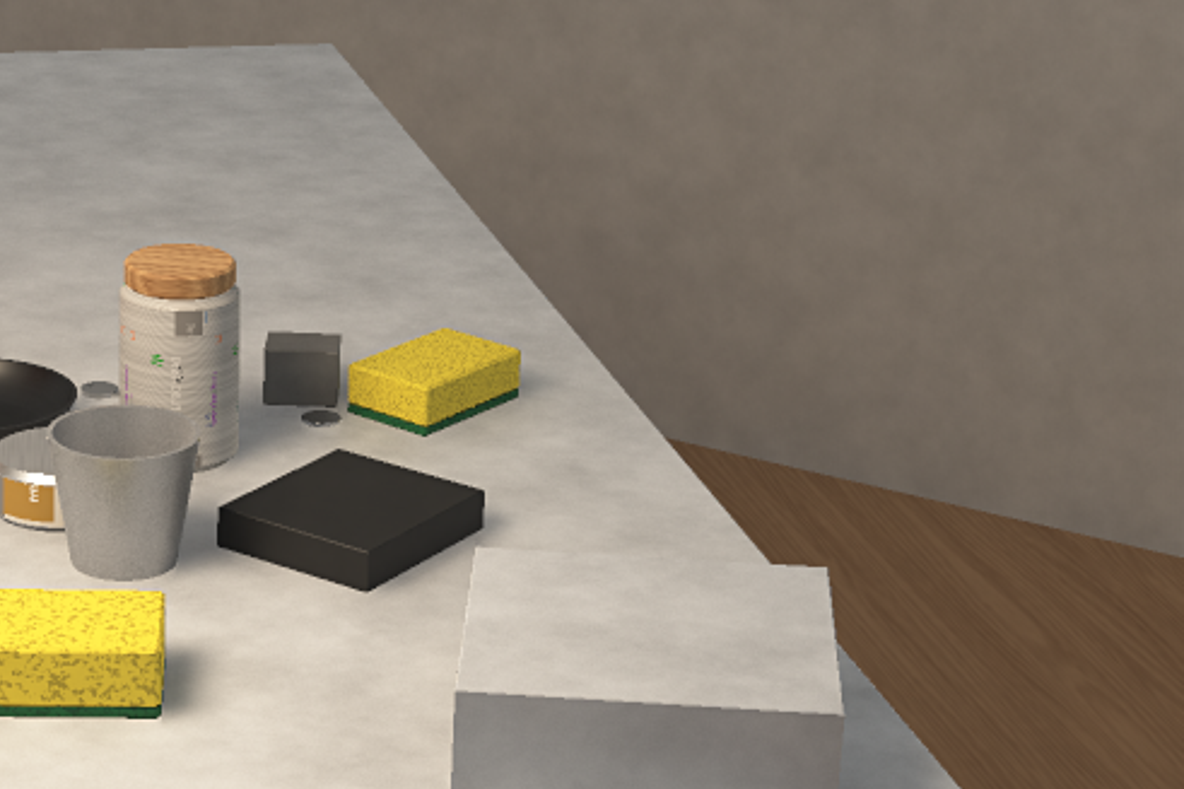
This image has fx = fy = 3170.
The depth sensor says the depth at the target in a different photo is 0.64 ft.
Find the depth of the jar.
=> 6.1 ft.
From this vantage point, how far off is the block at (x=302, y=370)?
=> 6.6 ft.
